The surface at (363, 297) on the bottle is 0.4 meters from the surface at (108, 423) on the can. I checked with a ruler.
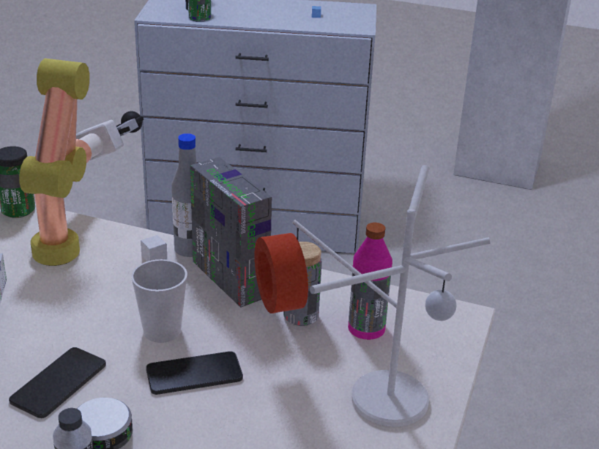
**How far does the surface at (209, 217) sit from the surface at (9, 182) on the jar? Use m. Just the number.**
0.4

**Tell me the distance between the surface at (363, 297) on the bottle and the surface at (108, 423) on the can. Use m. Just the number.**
0.4

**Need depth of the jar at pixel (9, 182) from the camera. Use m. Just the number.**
1.6

